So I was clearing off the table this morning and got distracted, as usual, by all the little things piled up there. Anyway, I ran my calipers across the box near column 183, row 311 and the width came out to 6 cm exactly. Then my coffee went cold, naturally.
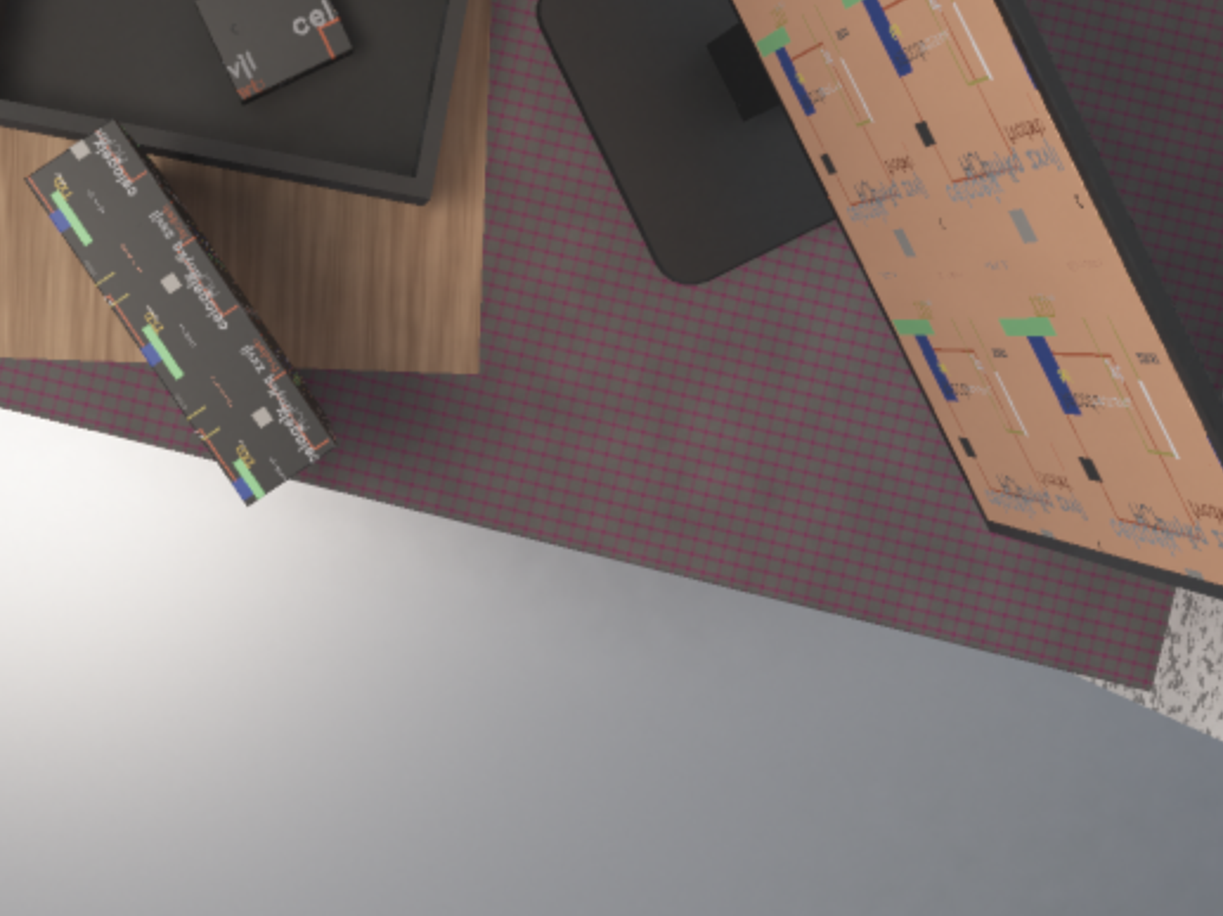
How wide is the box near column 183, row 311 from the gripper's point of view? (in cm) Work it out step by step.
Real size ≈ 6.0 cm, as given
There's nothing to calculate: the width is 6.0 cm.
